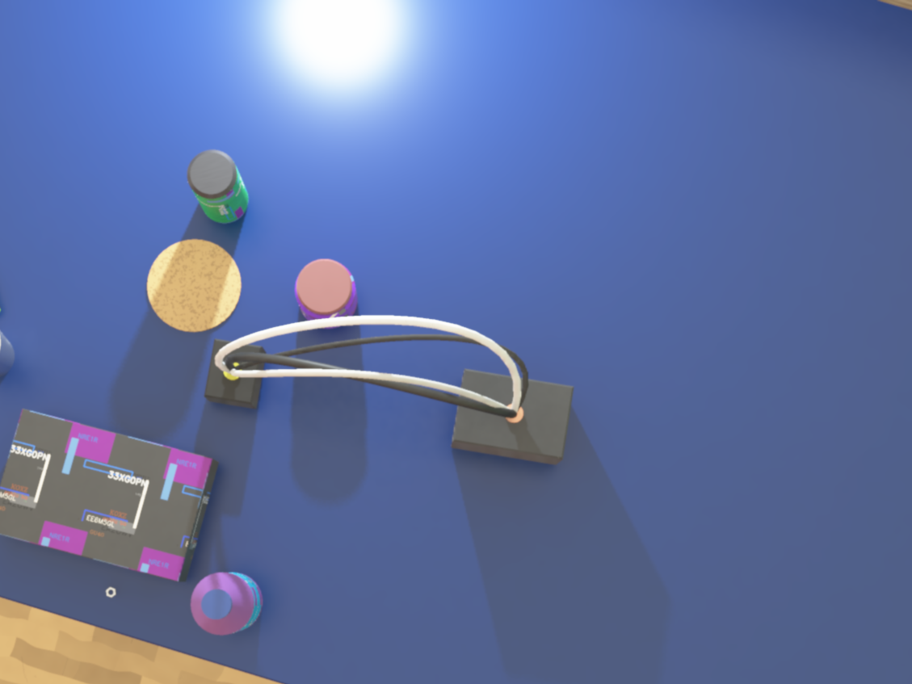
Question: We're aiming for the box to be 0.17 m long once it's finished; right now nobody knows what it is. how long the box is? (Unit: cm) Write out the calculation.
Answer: Distance from the camera ≈ 183.4 cm
Edges: (5, 469), (202, 521)
Size in the image = √((202 - 5)² + (521 - 469)²) = 204 px
Focal length ≈ 1720 px
Actual size = distance from the camera × size in the image / focal length = 183.4 × 204 / 1720 = 21.8 cm
